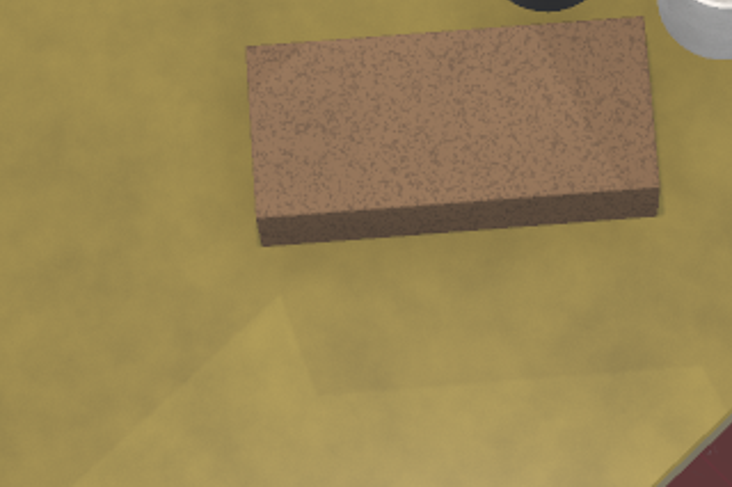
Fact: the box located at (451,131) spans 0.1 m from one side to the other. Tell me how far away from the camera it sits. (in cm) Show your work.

Actual span = 10.0 cm, as given
Edge pixels: (445, 33), (460, 229)
Span in the image = √((460 − 445)² + (229 − 33)²) = 197 px
Focal length ≈ 4340 px
Distance from the camera = focal length × actual span / span in the image = 4340 × 10.0 / 197 = 220.3 cm
